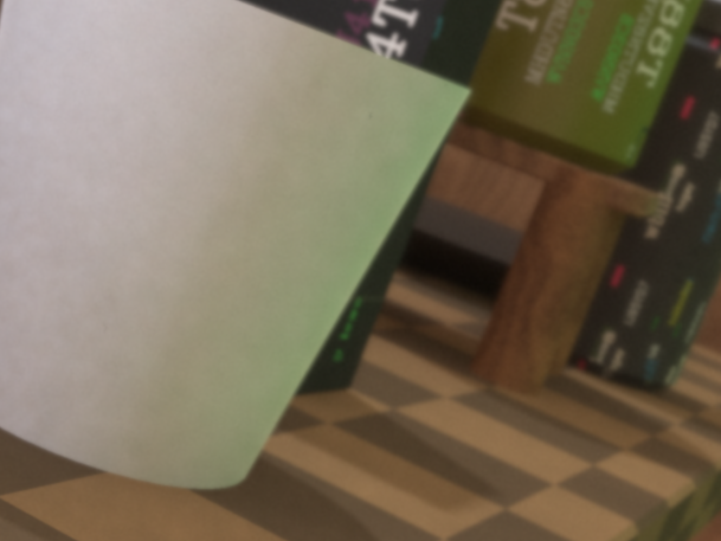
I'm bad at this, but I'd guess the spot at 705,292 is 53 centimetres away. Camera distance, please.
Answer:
60 centimetres.
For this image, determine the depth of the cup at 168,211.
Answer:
25 centimetres.
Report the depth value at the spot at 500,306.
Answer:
50 centimetres.
